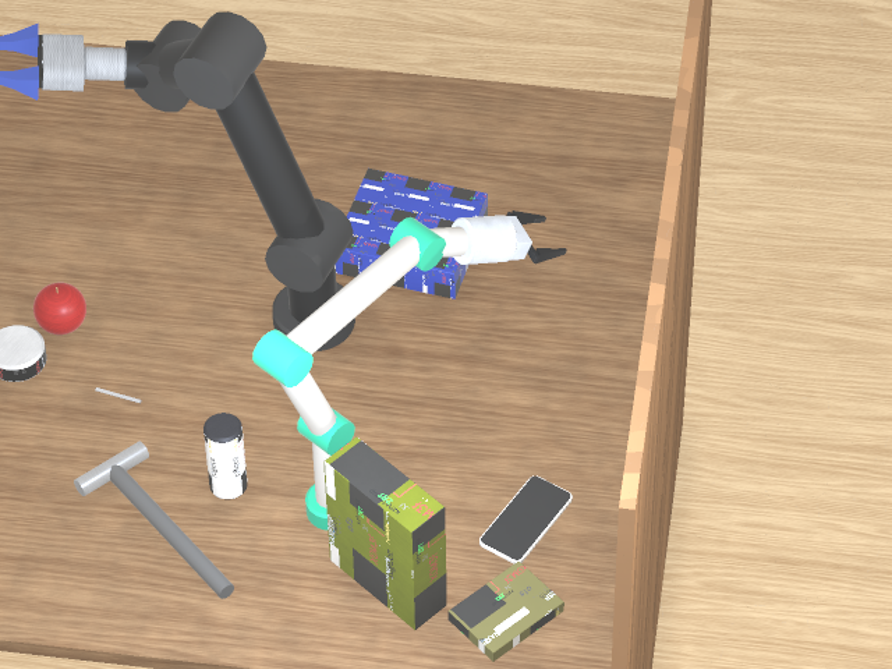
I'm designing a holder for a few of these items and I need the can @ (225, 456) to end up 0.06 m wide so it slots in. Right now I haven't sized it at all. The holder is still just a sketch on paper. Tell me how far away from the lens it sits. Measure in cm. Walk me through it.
Physical size ≈ 5.2 cm
Opposite edges: (206, 458), (243, 453)
Apparent size = sqrt((243 - 206)^2 + (458 - 453)^2) = 37 px
Focal length ≈ 3200 px
Distance = focal length * physical size / apparent size = 3200 * 5.2 / 37 = 449.7 cm
